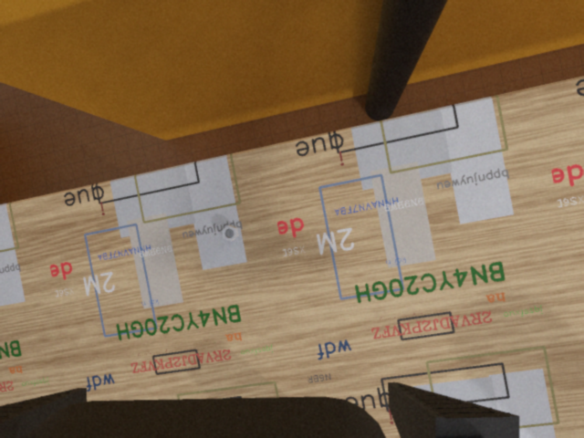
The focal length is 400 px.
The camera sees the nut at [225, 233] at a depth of 0.366 m.
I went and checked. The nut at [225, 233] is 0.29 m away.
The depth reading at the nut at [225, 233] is 0.29 m.
